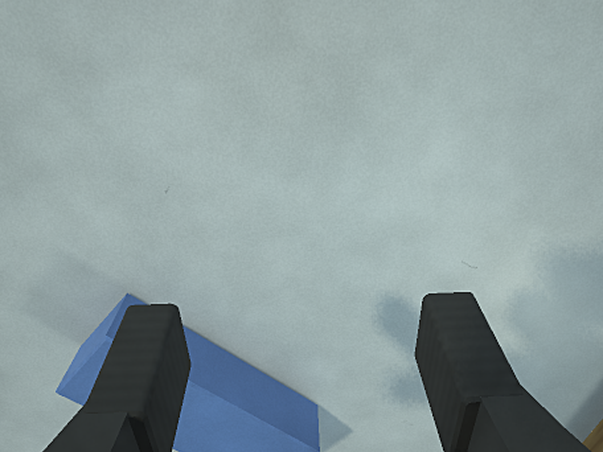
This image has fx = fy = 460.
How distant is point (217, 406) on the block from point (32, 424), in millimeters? 105 millimetres.
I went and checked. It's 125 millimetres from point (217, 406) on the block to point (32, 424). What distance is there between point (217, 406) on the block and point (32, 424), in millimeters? 125 millimetres.
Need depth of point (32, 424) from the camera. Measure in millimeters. 256 millimetres.
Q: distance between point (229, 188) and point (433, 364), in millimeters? 118 millimetres.
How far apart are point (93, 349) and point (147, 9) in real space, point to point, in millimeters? 132 millimetres.
